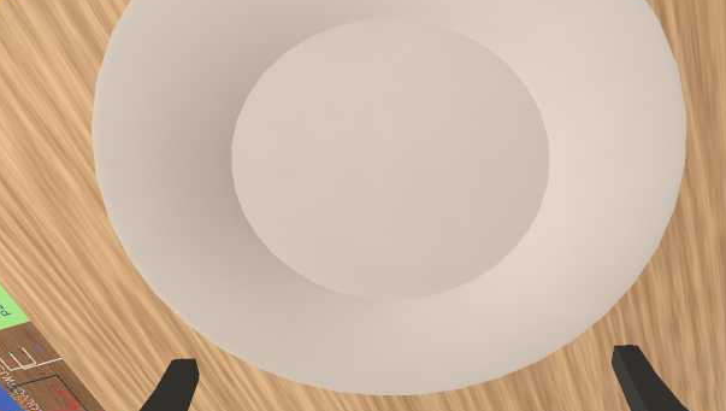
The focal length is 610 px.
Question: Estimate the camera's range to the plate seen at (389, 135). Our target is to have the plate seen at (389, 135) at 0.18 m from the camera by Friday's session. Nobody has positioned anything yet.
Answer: ~0.211 m.

